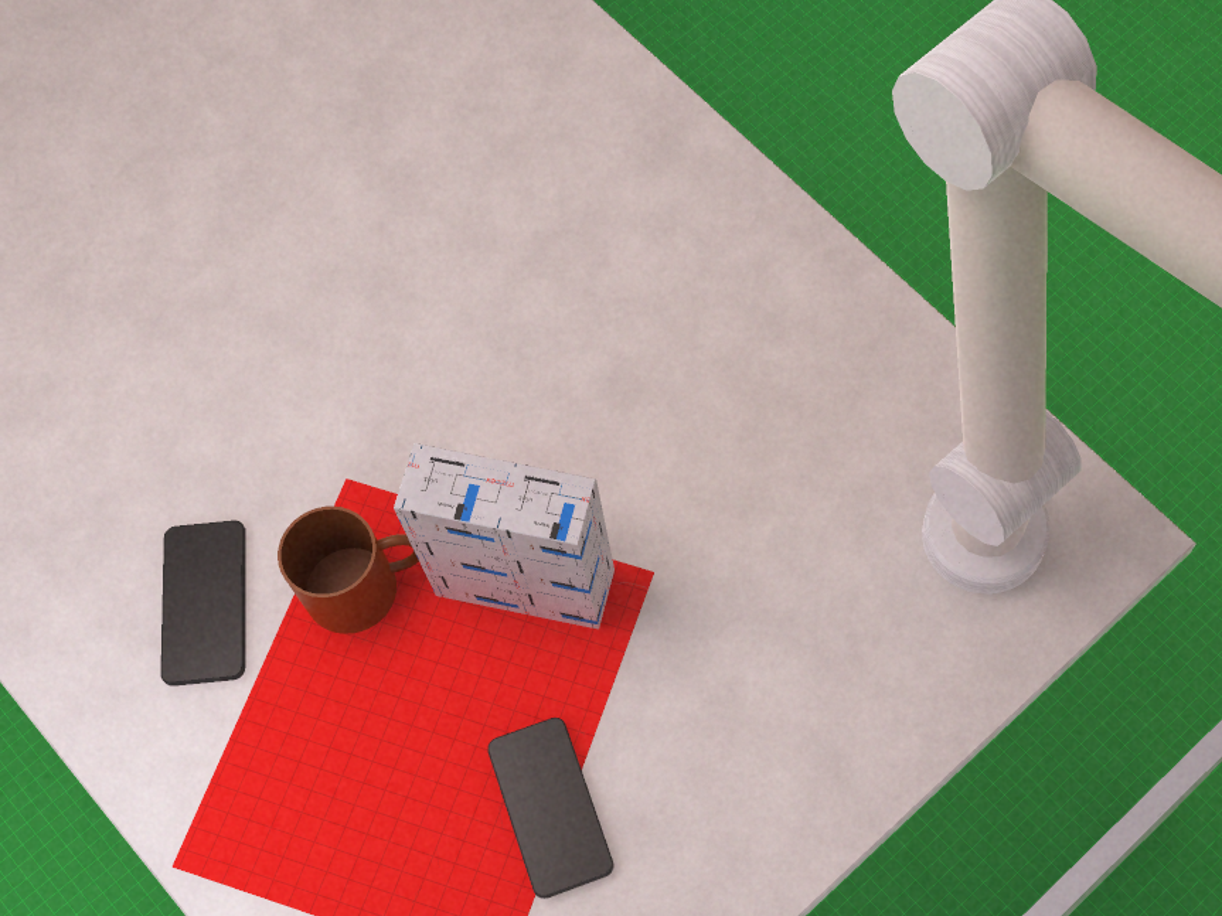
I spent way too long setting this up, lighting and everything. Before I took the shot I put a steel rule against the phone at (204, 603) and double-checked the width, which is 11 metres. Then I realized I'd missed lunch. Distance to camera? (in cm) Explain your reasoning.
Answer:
11 metres can't be right, so I'll go by the picture.
True size ≈ 7.7 cm
Opposite edges: (163, 602), (245, 604)
Apparent size = sqrt((245 - 163)^2 + (604 - 602)^2) = 82 px
Focal length ≈ 1730 px
Distance = focal length * true size / apparent size = 1730 * 7.7 / 82 = 162.5 cm
